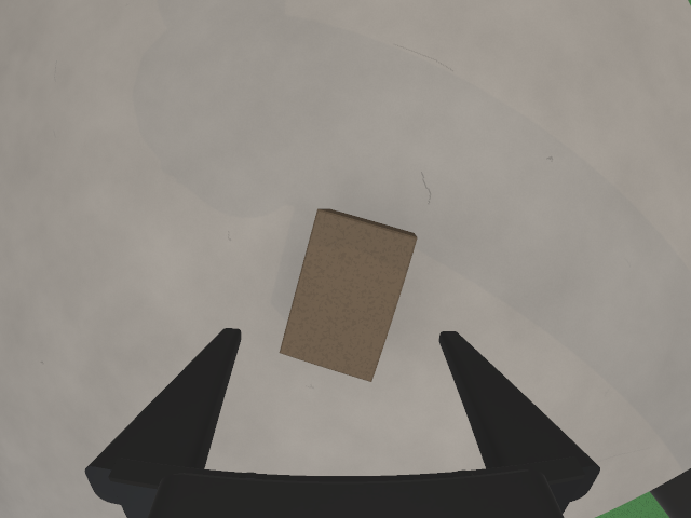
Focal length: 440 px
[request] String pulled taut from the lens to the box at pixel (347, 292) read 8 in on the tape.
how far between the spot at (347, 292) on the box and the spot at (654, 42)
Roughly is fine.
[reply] approximately 10 in
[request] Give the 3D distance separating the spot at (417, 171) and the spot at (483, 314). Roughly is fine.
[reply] approximately 3 in
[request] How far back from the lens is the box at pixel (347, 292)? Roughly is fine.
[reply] 8 in
